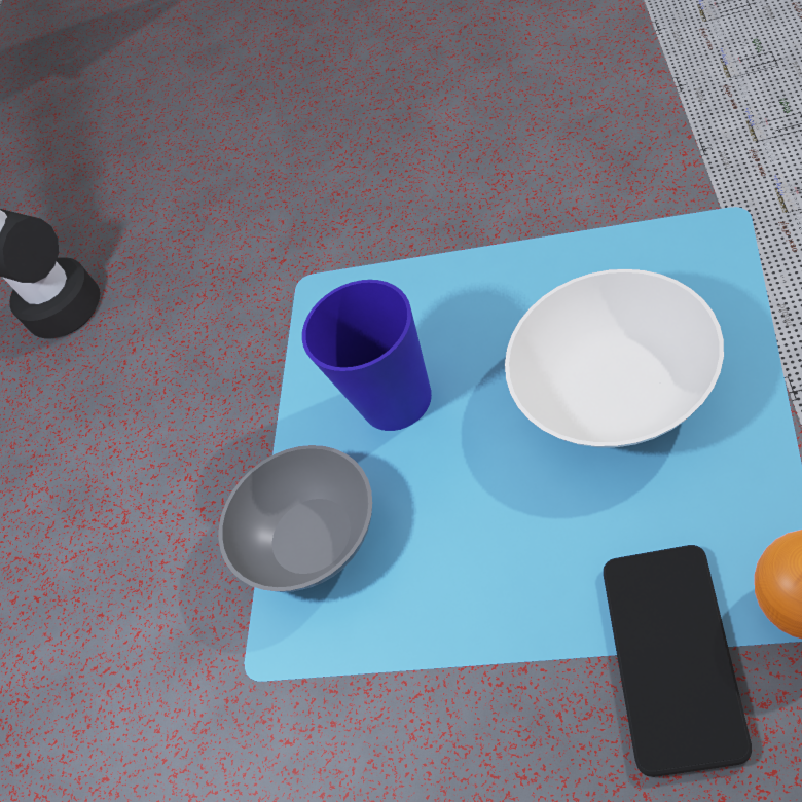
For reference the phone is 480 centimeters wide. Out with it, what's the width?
That 480 centimeters doesn't fit this picture. I'd estimate 6.8 centimeters.

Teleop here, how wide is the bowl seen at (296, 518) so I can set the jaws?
~11 centimeters

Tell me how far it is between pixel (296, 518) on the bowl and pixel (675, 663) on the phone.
~29.8 centimeters

